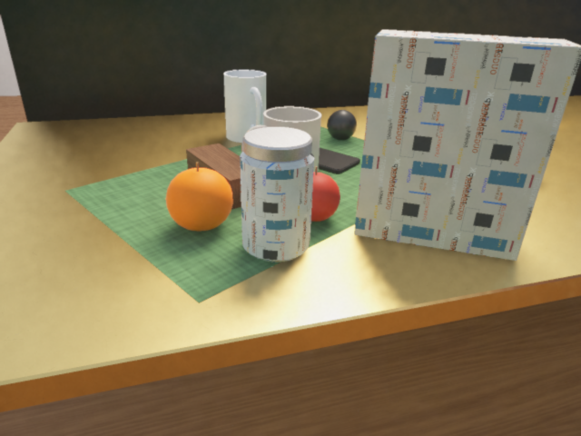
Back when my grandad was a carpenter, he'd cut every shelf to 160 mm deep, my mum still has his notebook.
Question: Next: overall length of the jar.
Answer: About 133 mm, I think.

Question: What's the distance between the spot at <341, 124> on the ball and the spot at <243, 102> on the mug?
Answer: About 174 mm, straight-line.

